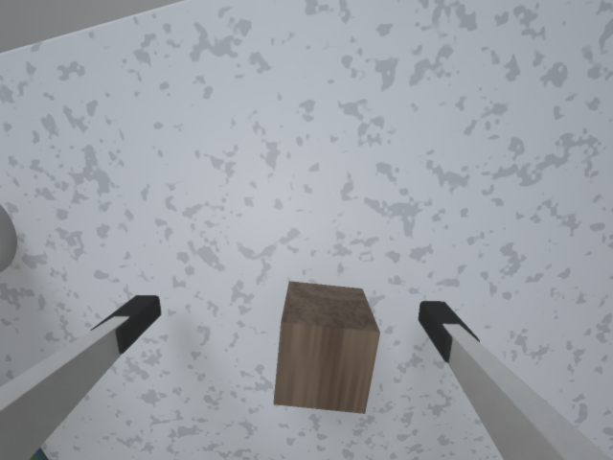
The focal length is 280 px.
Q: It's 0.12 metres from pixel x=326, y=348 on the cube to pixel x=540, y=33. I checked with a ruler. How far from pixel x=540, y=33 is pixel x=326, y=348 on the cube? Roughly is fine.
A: I get 0.12 metres.
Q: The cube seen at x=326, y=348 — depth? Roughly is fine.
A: The camera is 0.08 metres from the cube seen at x=326, y=348.
